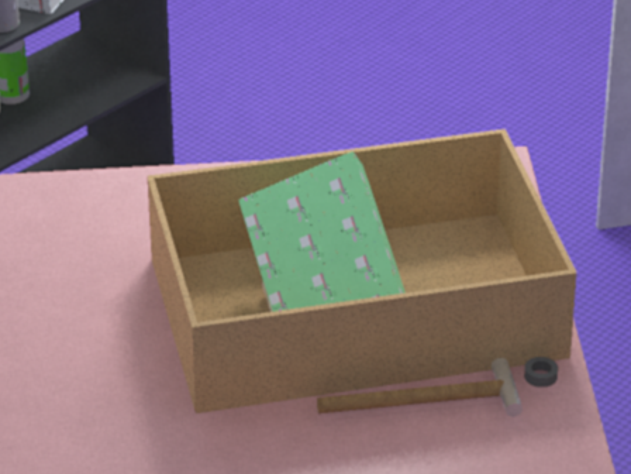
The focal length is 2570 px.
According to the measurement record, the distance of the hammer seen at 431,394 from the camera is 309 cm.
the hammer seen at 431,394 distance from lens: 309 cm.
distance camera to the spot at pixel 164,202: 327 cm.
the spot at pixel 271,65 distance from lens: 481 cm.
